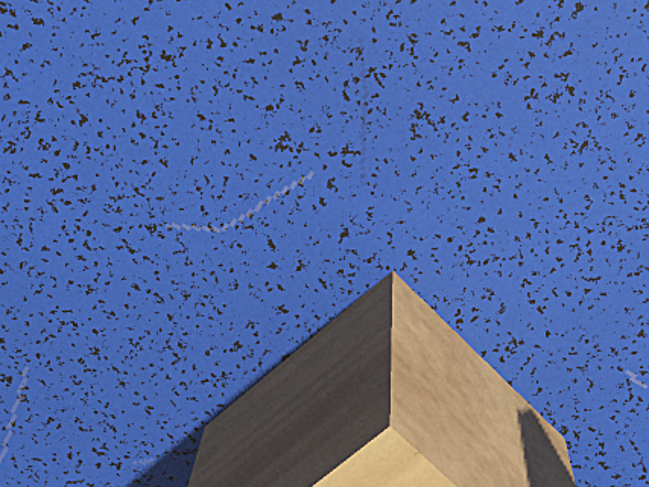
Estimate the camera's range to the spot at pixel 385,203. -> That's 16.5 cm.
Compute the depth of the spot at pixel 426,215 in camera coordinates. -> Roughly 16.5 cm from the viewpoint.
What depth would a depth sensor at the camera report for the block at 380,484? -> About 13.4 cm.
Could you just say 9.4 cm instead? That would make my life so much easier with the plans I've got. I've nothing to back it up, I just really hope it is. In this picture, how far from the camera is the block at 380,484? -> I'd say 13.4 cm.
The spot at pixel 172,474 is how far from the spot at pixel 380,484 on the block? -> 6.5 cm
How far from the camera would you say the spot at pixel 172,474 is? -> 18.9 cm from the camera.
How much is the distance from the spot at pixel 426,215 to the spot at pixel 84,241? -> Estimated: 5.4 cm.
